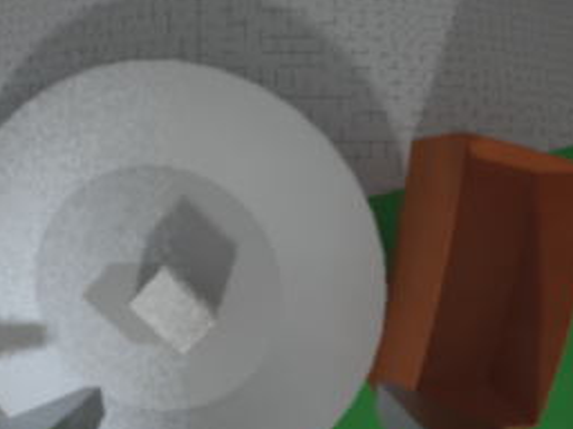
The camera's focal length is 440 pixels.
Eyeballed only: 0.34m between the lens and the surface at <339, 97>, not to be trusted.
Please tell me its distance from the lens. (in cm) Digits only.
24.2
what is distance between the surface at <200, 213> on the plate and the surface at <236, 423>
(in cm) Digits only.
12.9
